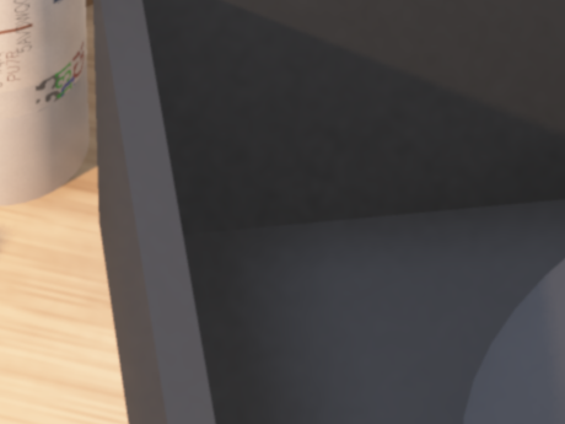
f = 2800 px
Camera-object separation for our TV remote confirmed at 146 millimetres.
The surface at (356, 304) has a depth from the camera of 875 millimetres.
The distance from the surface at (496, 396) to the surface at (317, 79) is 119 millimetres.
